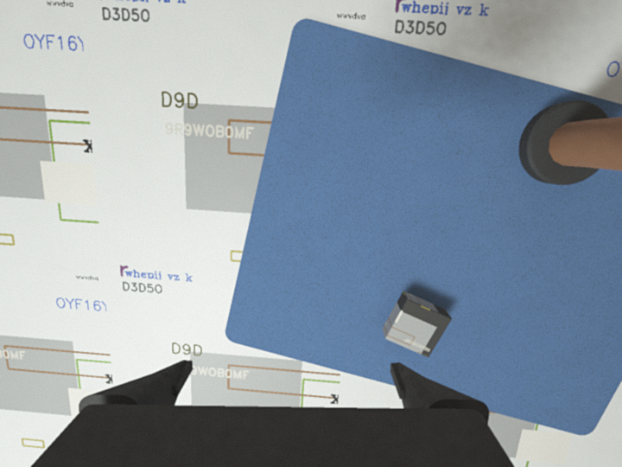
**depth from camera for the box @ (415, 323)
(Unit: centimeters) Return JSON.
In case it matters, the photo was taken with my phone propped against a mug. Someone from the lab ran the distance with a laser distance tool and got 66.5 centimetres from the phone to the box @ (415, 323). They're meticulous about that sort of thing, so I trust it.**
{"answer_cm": 66.5}

